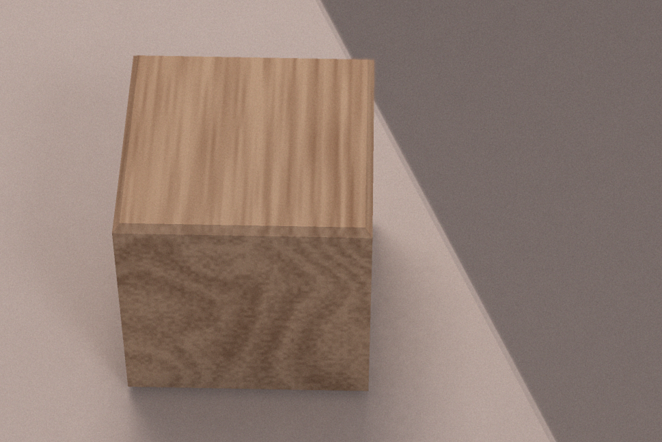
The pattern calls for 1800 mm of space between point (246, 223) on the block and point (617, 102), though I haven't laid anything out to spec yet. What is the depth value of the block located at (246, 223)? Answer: 405 mm.
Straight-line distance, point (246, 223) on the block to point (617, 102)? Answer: 1463 mm.
